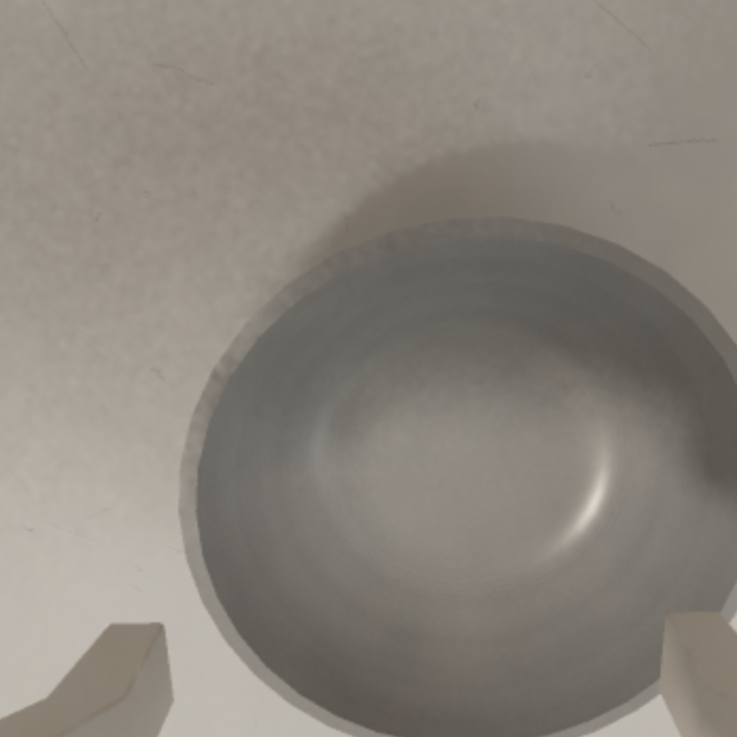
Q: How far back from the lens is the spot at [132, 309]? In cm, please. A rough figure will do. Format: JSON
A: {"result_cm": 17}
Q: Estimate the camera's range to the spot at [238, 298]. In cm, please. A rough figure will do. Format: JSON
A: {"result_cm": 17}
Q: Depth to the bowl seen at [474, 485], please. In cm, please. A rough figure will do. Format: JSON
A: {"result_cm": 17}
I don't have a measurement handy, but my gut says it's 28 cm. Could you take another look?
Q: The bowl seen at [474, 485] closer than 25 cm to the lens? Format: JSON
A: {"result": true}
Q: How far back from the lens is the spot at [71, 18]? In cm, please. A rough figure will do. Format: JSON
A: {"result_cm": 16}
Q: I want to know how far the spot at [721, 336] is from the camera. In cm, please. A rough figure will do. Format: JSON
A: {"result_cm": 14}
